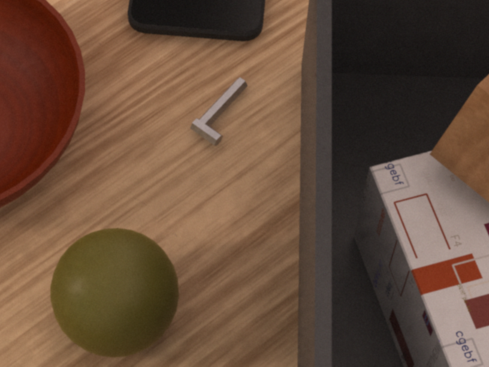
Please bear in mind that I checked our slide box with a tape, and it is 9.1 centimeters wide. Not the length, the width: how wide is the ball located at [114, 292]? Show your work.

Depth ~ 62.8 cm
Edges: (50, 296), (178, 288)
Size in the image = sqrt((178 - 50)**2 + (296 - 288)**2) = 128 px
Focal length ~ 1310 px
True size = depth * size in the image / focal length = 62.8 * 128 / 1310 = 6.1 cm
